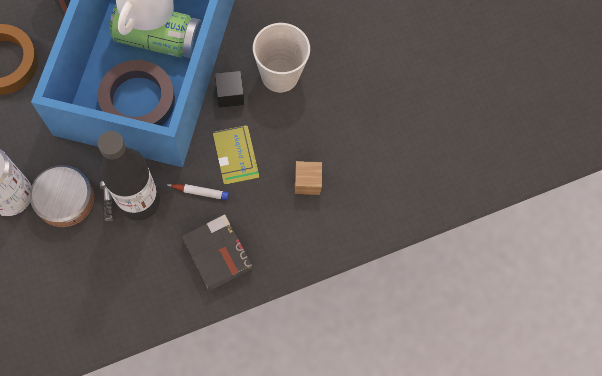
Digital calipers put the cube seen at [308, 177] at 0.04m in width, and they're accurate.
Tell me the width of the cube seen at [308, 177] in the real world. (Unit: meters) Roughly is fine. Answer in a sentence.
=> The span of the cube seen at [308, 177] from edge to edge is 0.04m.
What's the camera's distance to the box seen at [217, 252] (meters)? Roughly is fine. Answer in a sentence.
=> The z-distance from the camera to the box seen at [217, 252] is 1.15m.
